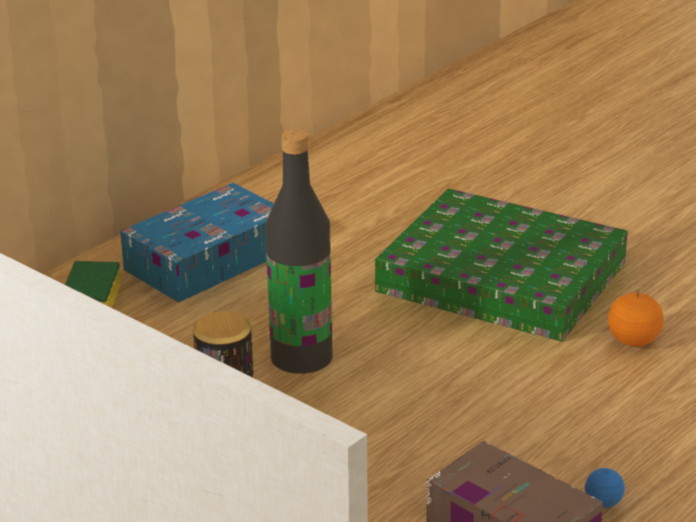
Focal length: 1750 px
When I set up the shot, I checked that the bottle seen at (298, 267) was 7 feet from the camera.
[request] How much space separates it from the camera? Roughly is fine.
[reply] 7 feet
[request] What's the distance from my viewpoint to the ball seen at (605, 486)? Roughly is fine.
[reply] 6 feet
